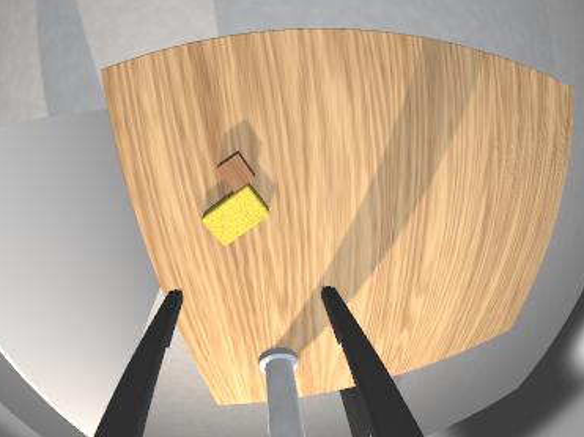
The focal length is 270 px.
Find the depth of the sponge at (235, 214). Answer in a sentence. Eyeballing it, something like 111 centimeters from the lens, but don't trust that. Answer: Its depth is about 37.5 centimeters.
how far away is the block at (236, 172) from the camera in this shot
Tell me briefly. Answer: Somewhere near 34.8 centimeters.
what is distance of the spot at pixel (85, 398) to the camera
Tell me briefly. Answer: 45 centimeters, roughly.
